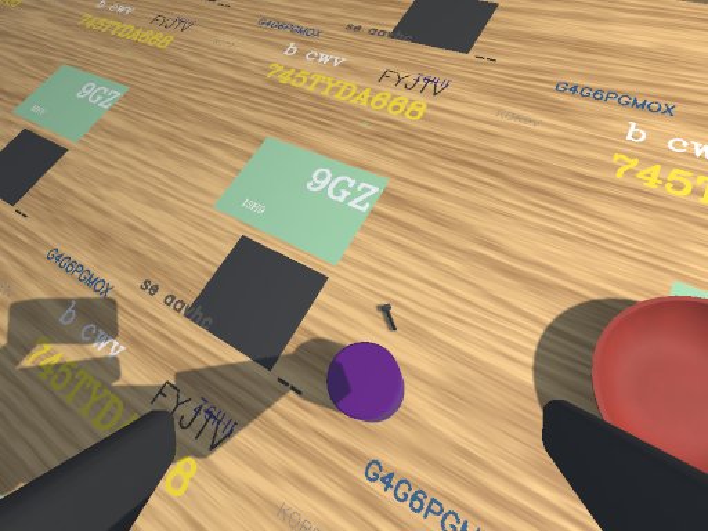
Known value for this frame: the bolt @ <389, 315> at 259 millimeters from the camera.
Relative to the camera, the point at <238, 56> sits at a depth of 423 millimeters.
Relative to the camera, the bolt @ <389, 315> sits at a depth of 259 millimeters.
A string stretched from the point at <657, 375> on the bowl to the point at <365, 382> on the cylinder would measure 173 millimeters.
